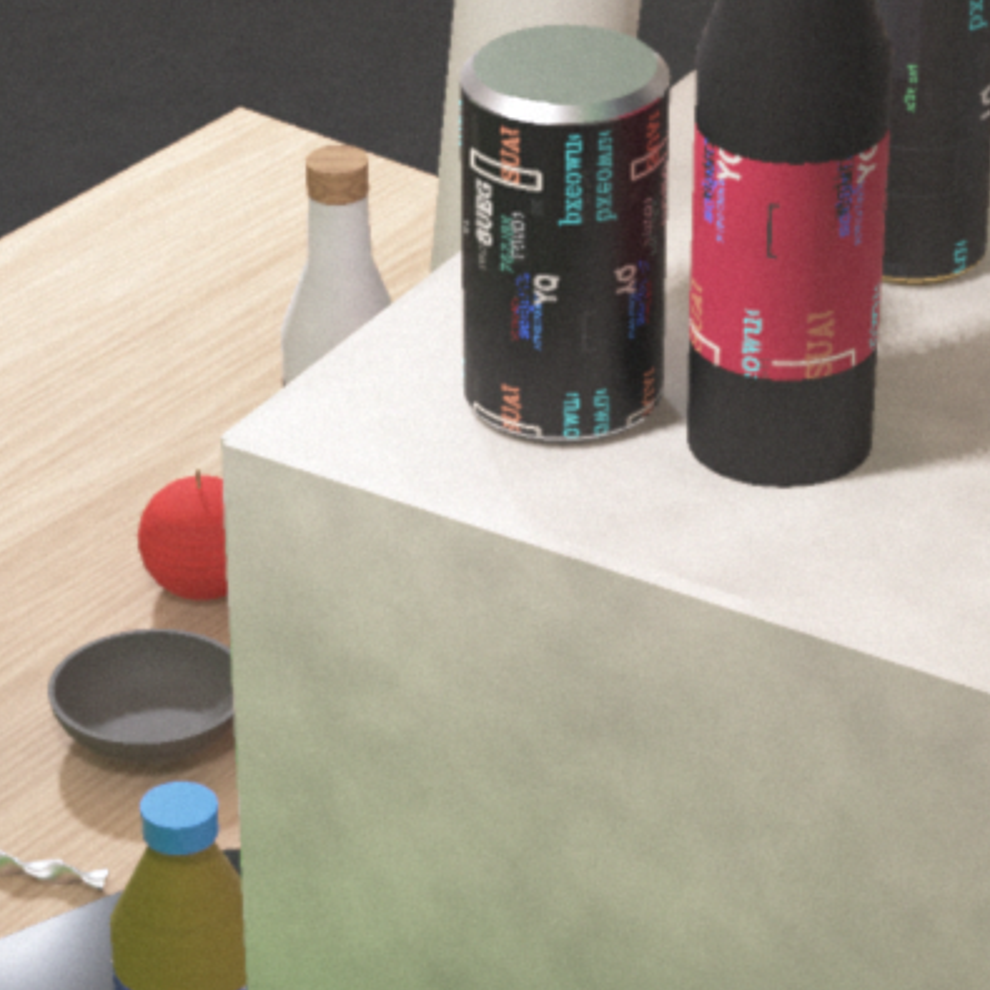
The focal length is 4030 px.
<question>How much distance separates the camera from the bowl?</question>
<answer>1.95 m</answer>
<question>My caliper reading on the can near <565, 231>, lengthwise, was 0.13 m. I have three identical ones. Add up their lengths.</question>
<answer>0.39 m</answer>
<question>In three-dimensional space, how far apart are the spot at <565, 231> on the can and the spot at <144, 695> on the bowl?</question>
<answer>0.71 m</answer>
